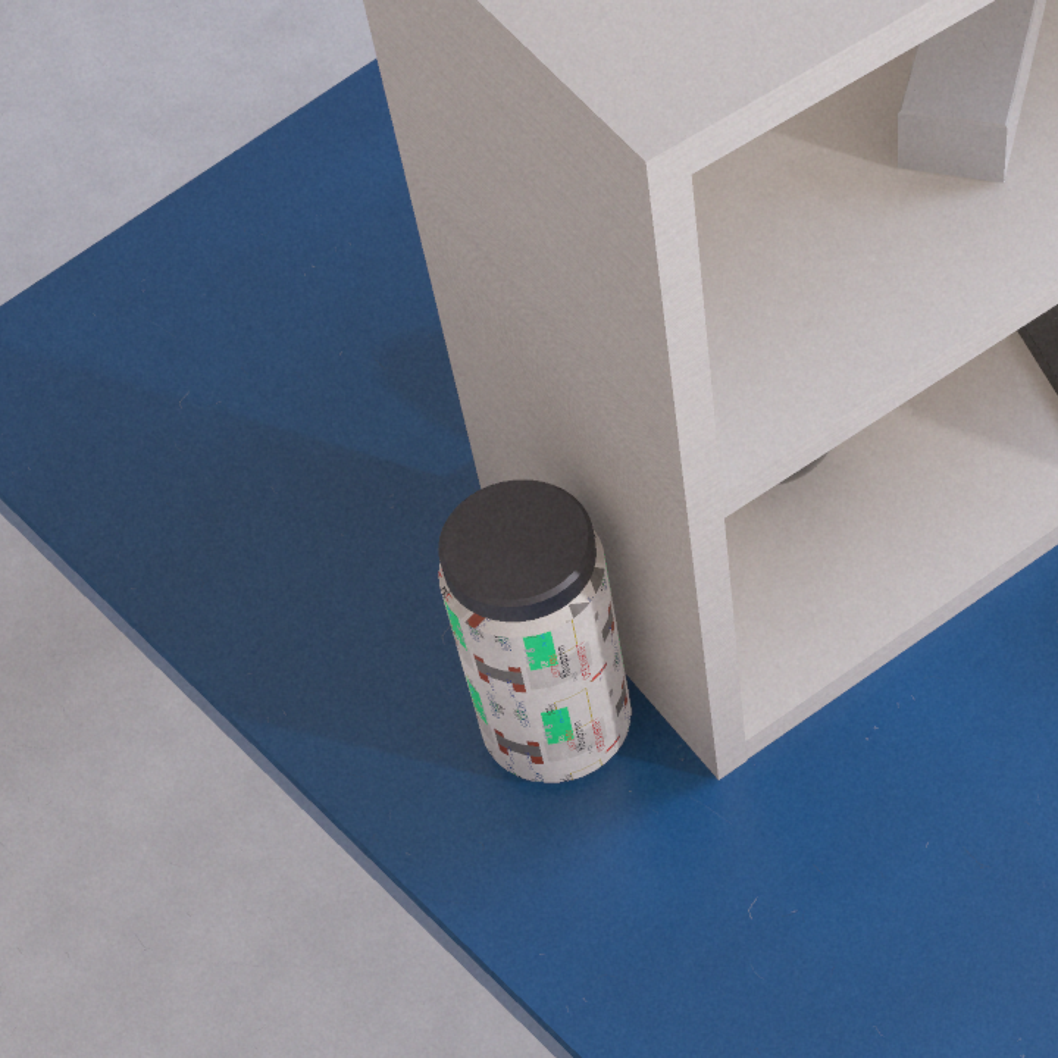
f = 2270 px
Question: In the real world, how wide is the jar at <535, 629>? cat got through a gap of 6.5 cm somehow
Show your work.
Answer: Distance from the camera ≈ 92.6 cm
Endpoints: (458, 645), (614, 616)
Size in pixels = √((614 - 458)² + (645 - 616)²) = 159 px
Real size = distance from the camera × size in pixels / focal length = 92.6 × 159 / 2270 = 6.5 cm
